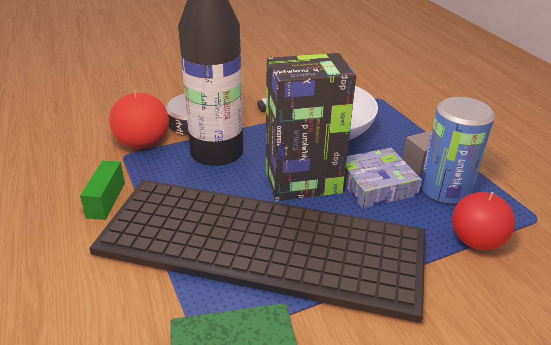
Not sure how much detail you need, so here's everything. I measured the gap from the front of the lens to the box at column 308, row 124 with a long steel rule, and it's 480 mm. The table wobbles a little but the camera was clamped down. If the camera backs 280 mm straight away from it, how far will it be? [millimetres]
760 mm
